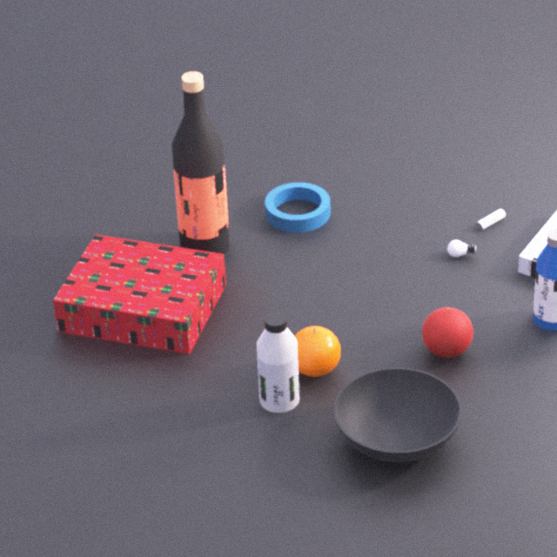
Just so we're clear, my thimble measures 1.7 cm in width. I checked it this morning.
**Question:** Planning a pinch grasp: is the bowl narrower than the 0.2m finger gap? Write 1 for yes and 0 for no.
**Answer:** 1

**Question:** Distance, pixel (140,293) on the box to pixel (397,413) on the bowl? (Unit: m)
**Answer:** 0.42m

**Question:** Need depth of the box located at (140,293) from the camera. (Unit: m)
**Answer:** 2.62m

